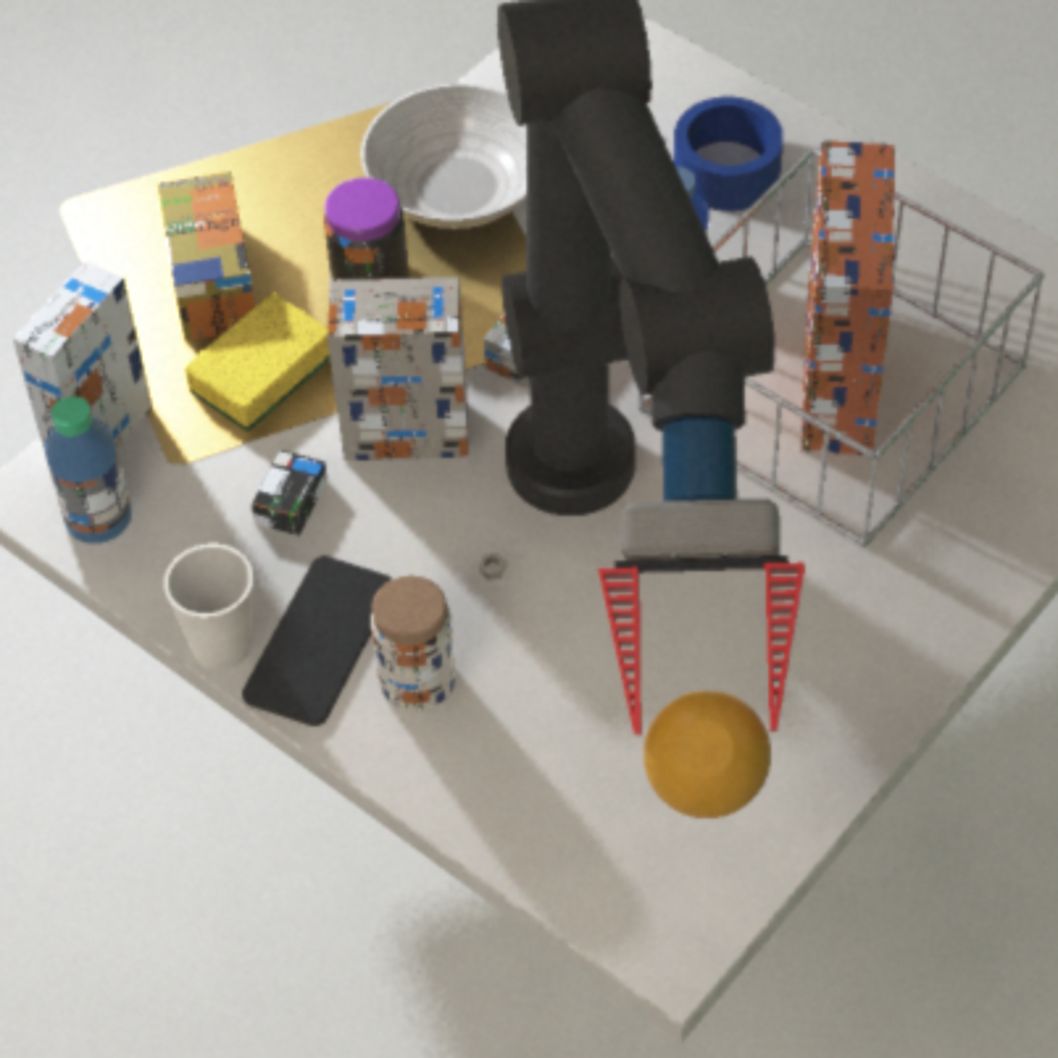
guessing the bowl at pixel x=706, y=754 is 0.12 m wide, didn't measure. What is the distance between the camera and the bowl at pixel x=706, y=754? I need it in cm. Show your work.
Actual span ≈ 8.3 cm
Edges: (643, 754), (769, 754)
Span in pixels = 769 − 643 = 126 px
Focal length ≈ 2610 px
Distance from the camera = focal length × actual span ÷ span in pixels = 2610 × 8.3 ÷ 126 = 171.9 cm
